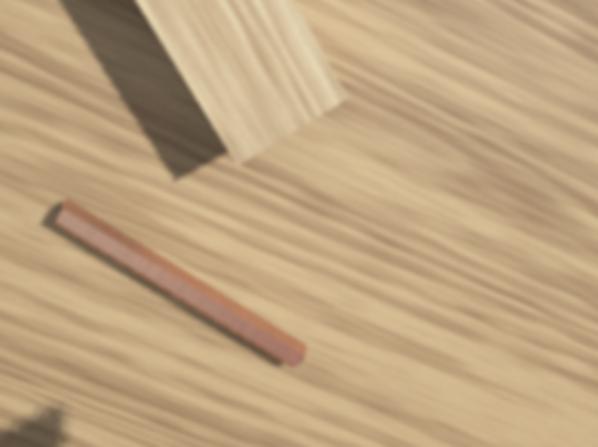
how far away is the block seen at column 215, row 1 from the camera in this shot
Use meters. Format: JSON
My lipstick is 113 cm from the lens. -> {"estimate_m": 0.156}
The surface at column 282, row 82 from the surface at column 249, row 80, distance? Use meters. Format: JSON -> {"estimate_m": 0.007}
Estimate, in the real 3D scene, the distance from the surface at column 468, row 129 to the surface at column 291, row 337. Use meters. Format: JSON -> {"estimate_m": 0.069}
